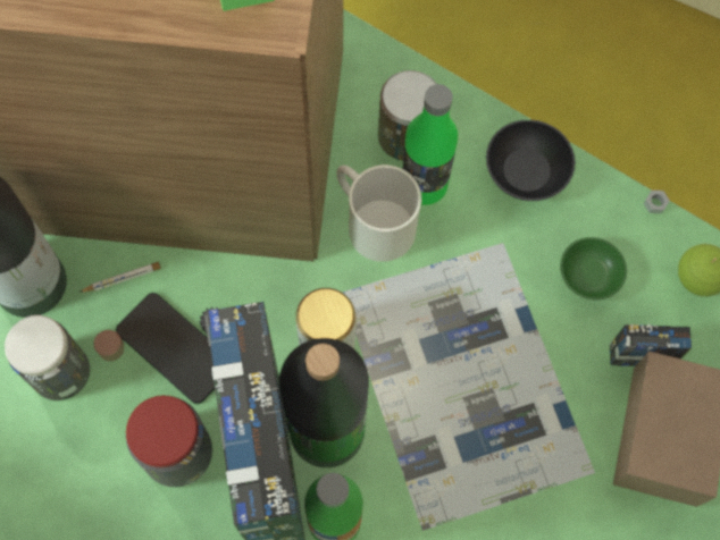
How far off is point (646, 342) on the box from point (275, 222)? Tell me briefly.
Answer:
roughly 43.8 cm
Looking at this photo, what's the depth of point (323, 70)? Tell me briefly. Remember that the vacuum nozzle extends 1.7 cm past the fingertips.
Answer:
117.1 cm or so.
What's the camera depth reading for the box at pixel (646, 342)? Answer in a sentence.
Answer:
It's about 129.3 cm away.
